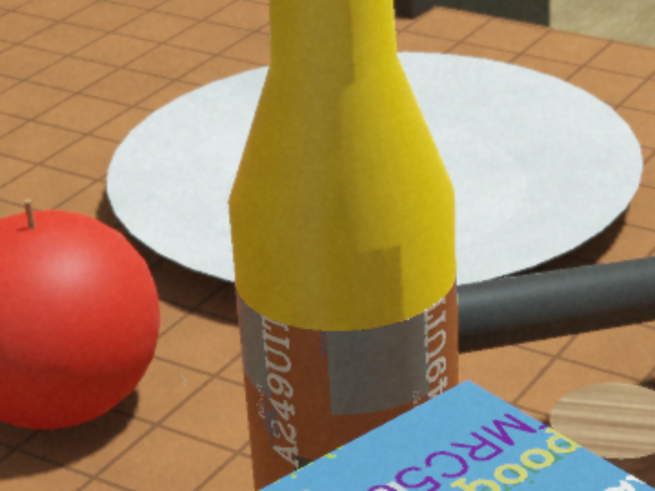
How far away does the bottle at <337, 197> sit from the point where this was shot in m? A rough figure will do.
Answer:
0.43 m
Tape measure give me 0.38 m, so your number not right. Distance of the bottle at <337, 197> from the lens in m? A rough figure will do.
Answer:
0.38 m
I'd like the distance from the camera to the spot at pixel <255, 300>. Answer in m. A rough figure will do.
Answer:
0.4 m
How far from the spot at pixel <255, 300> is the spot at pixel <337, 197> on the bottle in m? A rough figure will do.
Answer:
0.04 m
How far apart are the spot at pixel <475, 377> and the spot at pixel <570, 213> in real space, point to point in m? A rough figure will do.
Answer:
0.1 m
